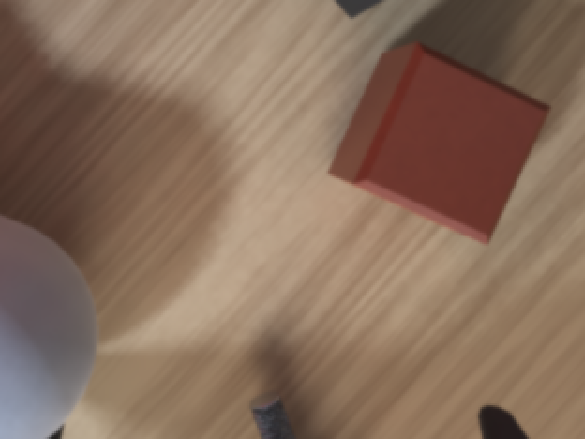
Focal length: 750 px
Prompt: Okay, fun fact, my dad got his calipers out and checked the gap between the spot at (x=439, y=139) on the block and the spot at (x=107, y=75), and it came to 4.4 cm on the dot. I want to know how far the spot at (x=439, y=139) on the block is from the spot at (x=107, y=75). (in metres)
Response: 0.044 m

